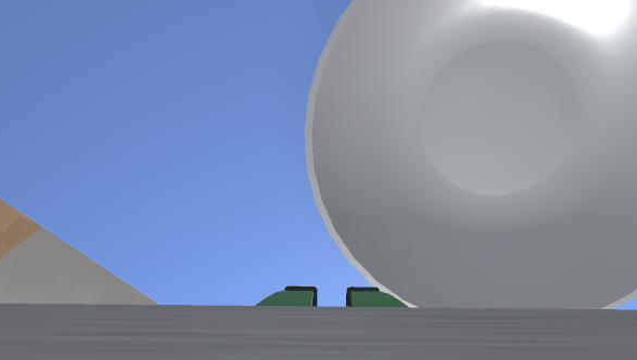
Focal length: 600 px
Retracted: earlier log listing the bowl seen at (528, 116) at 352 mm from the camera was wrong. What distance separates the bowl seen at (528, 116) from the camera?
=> Approximately 279 mm.
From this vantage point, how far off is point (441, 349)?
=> Approximately 93 mm.
